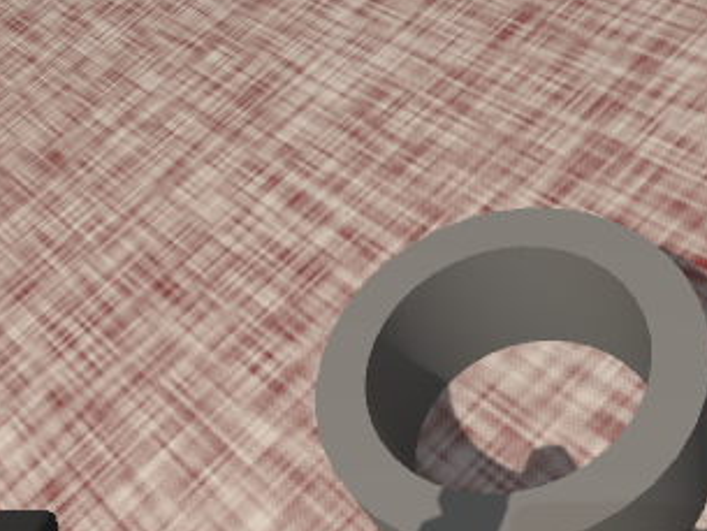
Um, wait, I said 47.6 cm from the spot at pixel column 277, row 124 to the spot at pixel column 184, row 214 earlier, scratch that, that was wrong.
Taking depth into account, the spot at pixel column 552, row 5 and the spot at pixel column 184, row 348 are 20.7 cm apart.
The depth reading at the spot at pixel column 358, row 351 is 26.4 cm.
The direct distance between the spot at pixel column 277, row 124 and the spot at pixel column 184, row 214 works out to 5.6 cm.
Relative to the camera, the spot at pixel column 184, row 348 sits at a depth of 35.3 cm.
